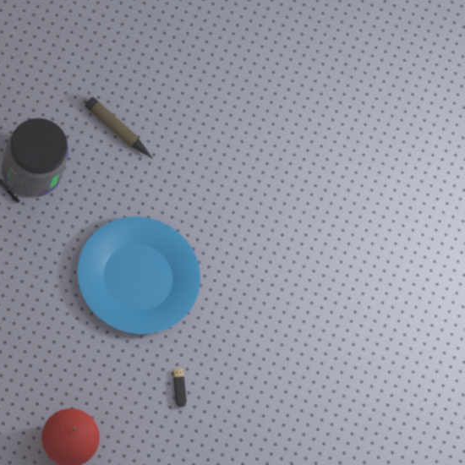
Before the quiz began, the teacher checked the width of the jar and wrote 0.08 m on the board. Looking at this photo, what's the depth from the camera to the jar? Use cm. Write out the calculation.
Physical size ≈ 8.0 cm (as stated)
Opposite edges: (6, 149), (64, 165)
Apparent size = √((64 - 6)² + (165 - 149)²) = 60 px
Focal length ≈ 2640 px
Distance from the camera = focal length × physical size / apparent size = 2640 × 8.0 / 60 = 352.0 cm
